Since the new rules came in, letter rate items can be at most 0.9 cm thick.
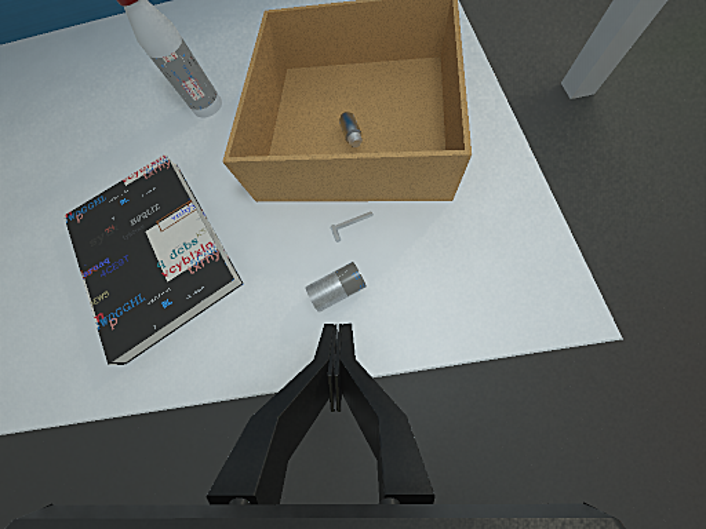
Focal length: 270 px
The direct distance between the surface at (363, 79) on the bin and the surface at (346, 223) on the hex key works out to 25.9 cm.
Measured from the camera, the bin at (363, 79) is 42.5 cm away.
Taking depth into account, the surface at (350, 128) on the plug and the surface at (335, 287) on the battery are 22.3 cm apart.
